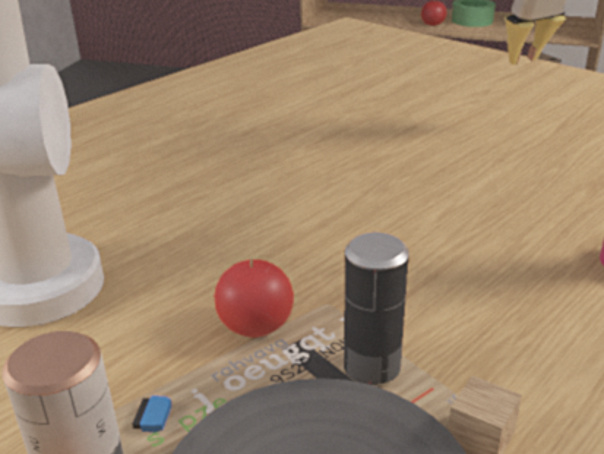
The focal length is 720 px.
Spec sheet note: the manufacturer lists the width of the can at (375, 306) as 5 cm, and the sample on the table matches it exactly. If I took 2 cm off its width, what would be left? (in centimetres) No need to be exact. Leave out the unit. 3
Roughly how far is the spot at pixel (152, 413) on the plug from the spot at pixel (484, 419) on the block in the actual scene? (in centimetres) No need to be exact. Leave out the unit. 27
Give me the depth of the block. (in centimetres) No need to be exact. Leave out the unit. 55
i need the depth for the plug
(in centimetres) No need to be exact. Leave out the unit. 61
